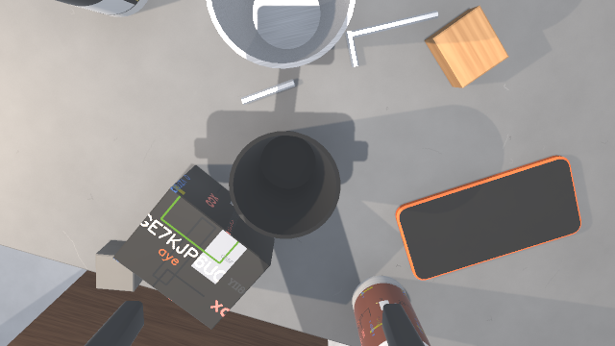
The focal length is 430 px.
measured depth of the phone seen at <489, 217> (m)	0.388
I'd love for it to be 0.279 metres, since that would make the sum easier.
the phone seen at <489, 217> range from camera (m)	0.388
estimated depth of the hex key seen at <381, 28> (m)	0.352
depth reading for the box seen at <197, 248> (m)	0.317
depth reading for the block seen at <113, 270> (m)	0.368
